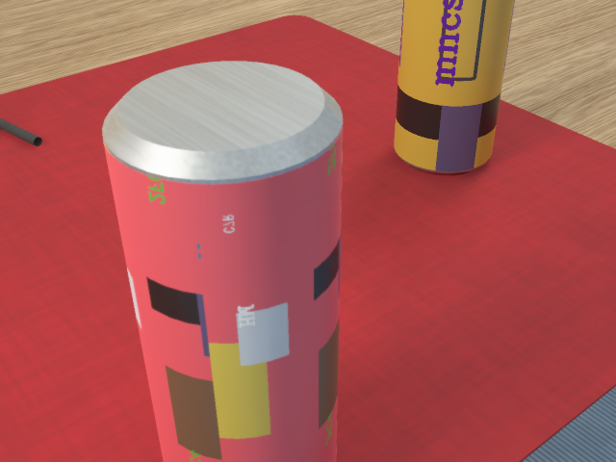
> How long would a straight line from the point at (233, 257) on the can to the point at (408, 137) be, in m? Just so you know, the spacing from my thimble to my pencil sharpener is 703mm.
0.249 m
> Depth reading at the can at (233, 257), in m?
0.157 m
